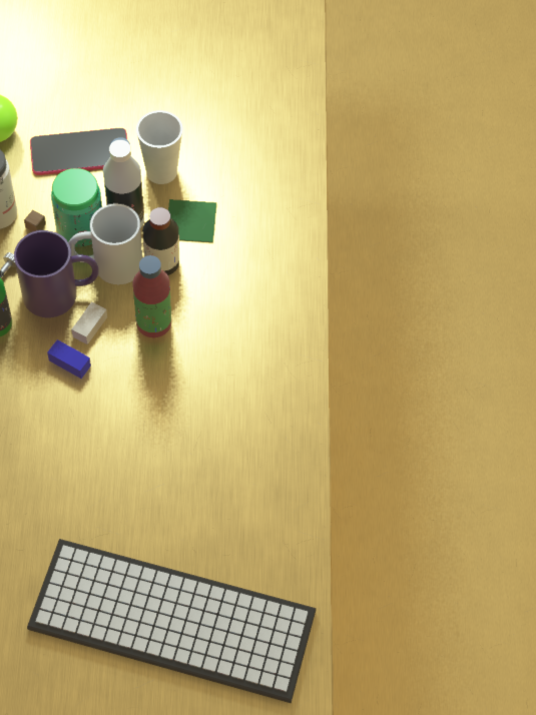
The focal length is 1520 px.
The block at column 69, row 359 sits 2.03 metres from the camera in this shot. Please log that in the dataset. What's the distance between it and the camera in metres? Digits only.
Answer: 2.03
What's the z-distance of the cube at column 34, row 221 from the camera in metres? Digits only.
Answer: 2.14
